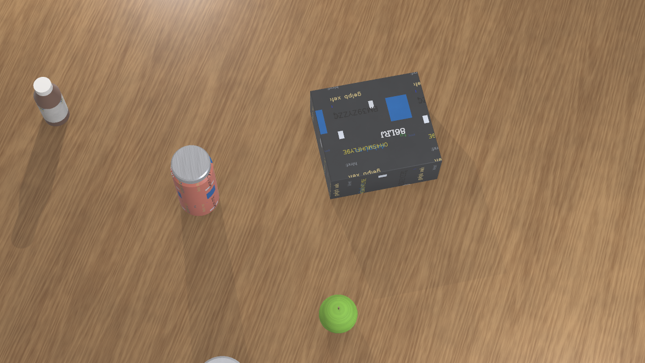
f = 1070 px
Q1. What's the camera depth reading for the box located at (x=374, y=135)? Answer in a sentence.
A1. The box located at (x=374, y=135) sits about 182 centimetres away.

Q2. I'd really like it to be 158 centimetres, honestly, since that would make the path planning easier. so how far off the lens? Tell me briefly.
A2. Estimated at 182 centimetres.

